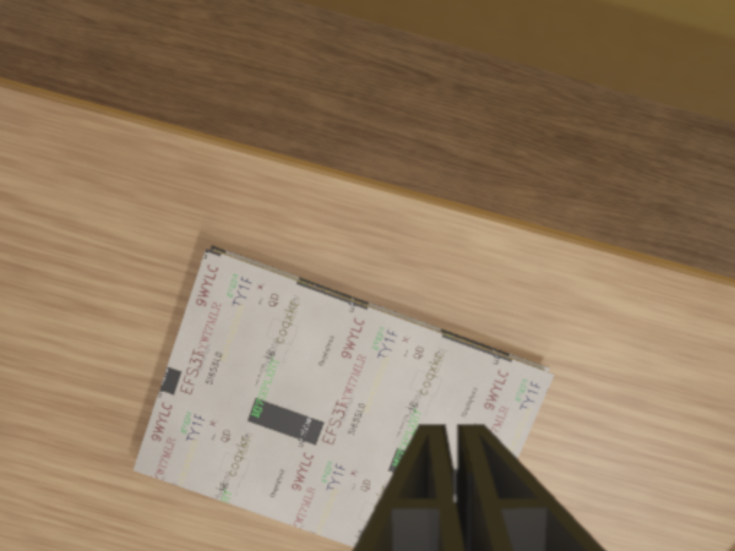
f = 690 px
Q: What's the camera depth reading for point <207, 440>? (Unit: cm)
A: 35.3 cm
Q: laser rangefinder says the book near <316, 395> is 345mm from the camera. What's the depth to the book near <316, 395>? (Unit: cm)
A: 34.5 cm
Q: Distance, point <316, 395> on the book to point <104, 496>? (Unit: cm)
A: 13 cm
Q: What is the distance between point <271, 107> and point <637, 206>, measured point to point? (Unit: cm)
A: 66.4 cm
